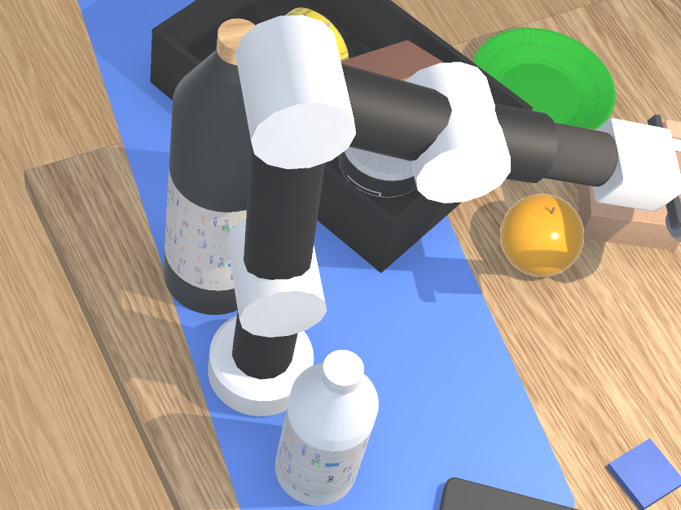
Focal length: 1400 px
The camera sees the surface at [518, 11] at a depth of 97.2 inches.
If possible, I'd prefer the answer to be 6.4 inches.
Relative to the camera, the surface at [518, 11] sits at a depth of 97.2 inches.
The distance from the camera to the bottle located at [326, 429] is 40.9 inches.
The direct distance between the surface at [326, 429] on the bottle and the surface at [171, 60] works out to 17.2 inches.
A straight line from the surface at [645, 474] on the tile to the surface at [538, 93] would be 16.7 inches long.
